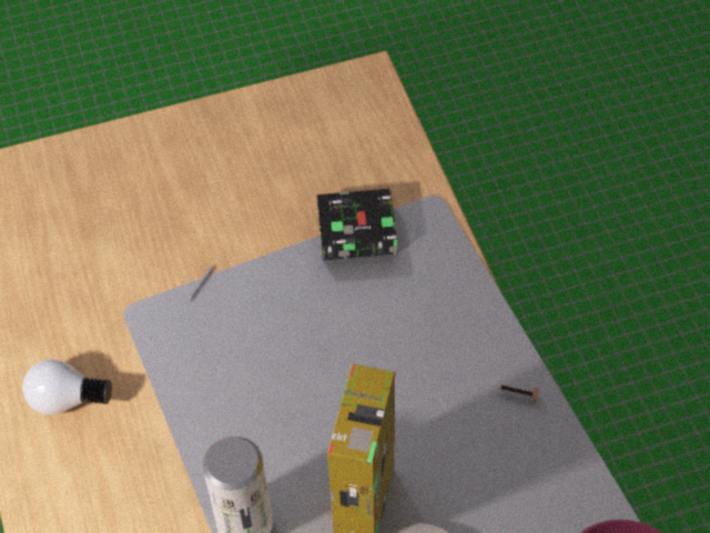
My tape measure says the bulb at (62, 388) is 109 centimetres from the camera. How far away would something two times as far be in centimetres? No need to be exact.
218 centimetres.
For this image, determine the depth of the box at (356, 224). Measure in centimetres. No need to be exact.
120 centimetres.
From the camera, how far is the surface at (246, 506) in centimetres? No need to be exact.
99 centimetres.
